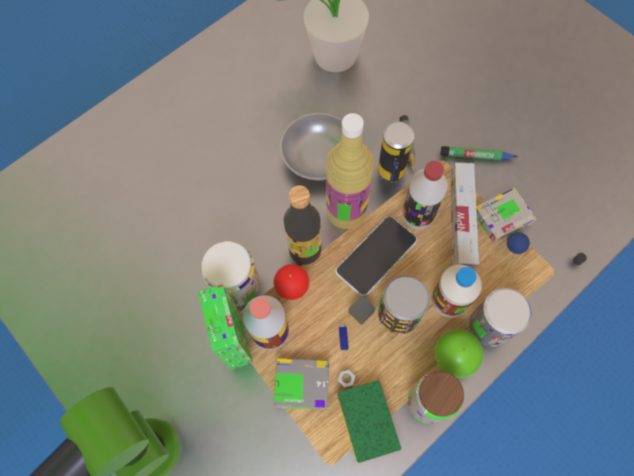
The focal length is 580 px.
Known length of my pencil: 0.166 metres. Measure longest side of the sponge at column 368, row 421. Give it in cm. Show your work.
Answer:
Depth ≈ 92.3 cm
Opposite edges: (358, 386), (379, 456)
Span in the image = sqrt((379 - 358)^2 + (456 - 386)^2) = 73 px
Physical span = depth * span in the image / focal length = 92.3 * 73 / 580 = 11.6 cm
